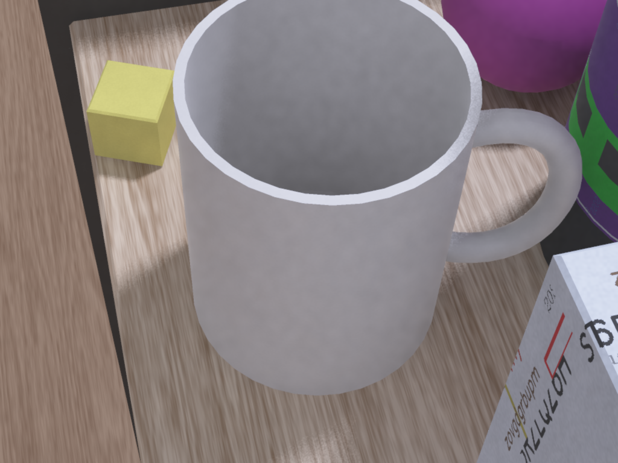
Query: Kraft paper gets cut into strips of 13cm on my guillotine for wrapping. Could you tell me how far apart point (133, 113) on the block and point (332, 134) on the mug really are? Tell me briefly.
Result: As the crow flies, point (133, 113) on the block to point (332, 134) on the mug is 7.1cm.
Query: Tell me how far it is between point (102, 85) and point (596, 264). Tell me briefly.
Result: Going straight from point (102, 85) to point (596, 264) covers 26.9cm.
